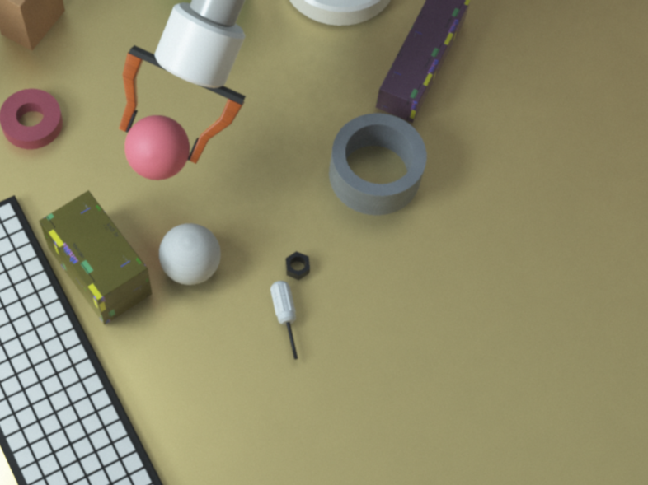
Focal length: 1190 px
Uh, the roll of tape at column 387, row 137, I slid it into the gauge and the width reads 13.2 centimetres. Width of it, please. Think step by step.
True span = 13.2 cm (as stated)
There's nothing to calculate: the width is 13.2 cm.
